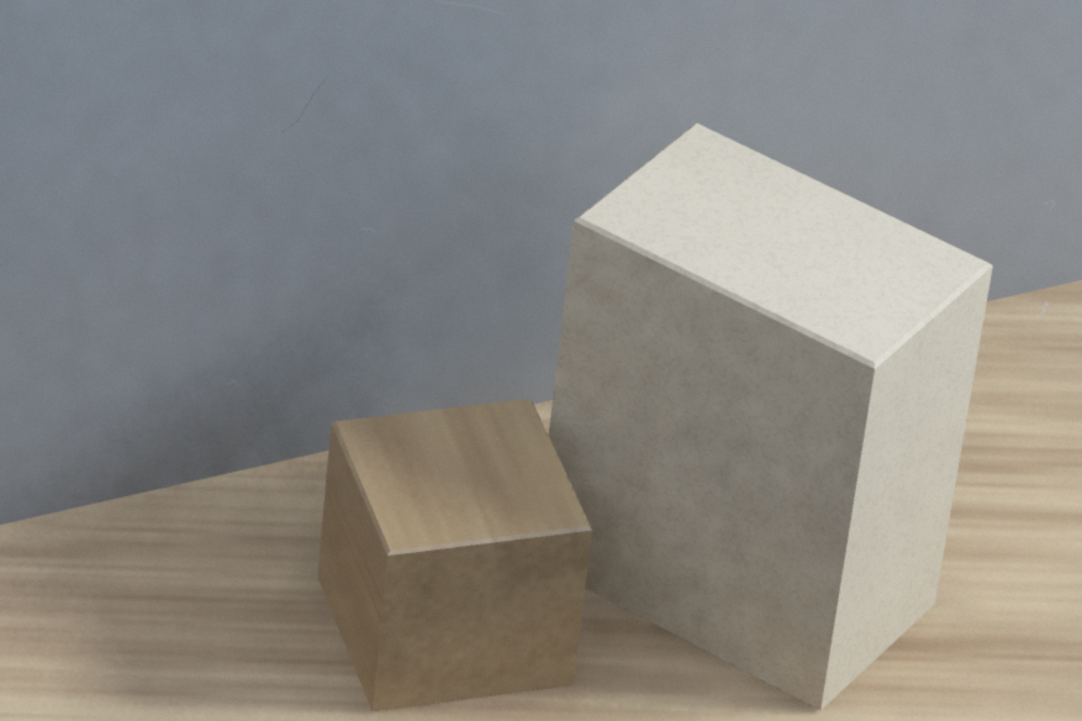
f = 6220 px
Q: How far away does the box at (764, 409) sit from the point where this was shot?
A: The box at (764, 409) sits 1182 millimeters from the camera.
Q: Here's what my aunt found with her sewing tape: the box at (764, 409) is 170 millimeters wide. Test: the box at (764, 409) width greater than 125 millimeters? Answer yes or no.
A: Yes
